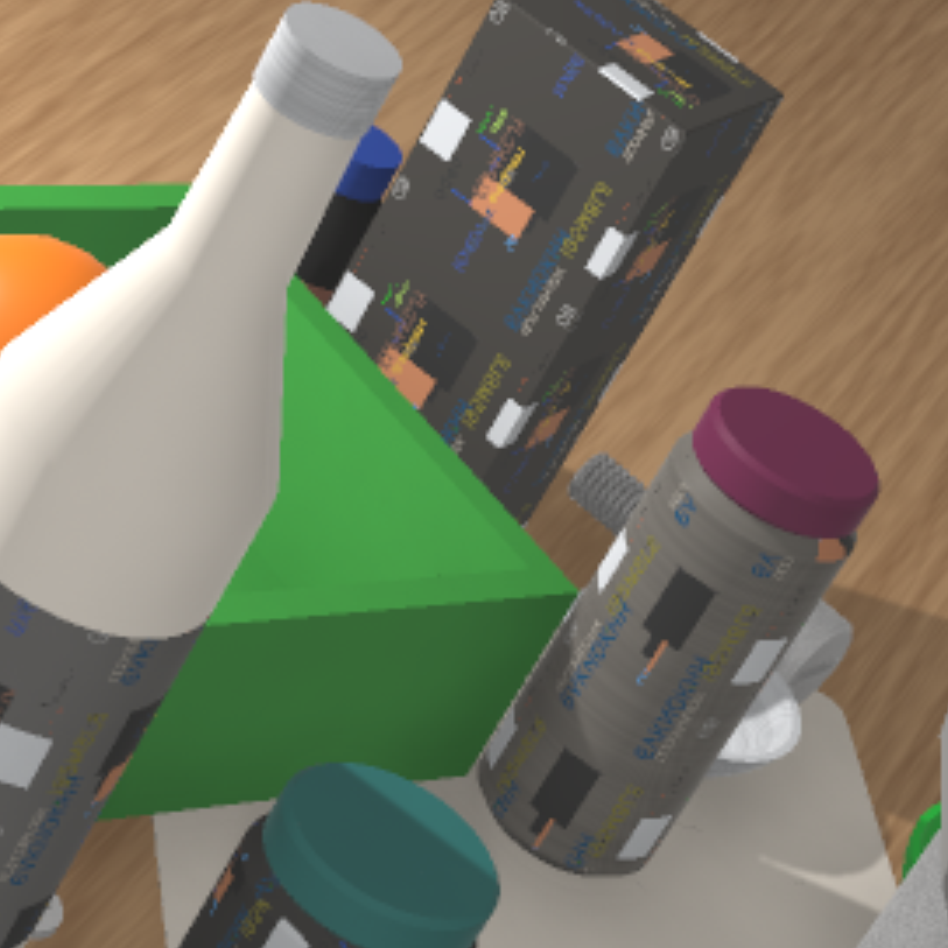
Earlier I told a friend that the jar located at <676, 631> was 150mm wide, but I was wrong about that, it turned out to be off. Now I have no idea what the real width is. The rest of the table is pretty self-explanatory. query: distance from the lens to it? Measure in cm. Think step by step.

True size ≈ 5.7 cm
Edge pixels: (593, 581), (759, 684)
Size in pixels = √((759 − 593)² + (684 − 581)²) = 195 px
Focal length ≈ 4670 px
Distance from the camera = focal length × true size / size in pixels = 4670 × 5.7 / 195 = 136.5 cm
